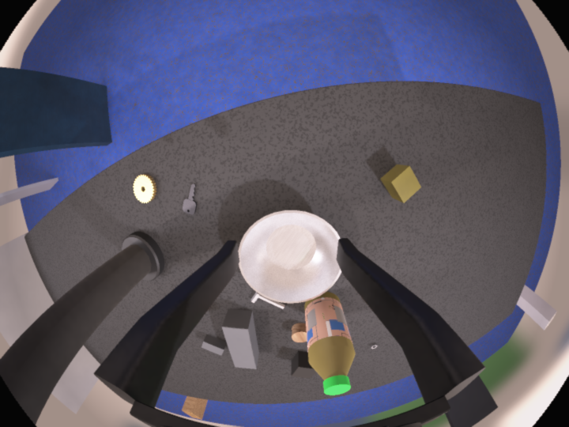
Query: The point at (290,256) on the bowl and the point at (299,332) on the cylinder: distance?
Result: around 14.4 centimetres
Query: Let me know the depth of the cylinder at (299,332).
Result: around 30.5 centimetres
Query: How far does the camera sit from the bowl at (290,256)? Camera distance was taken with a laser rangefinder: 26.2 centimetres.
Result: 26.2 centimetres
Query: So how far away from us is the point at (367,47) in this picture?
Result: around 83.7 centimetres
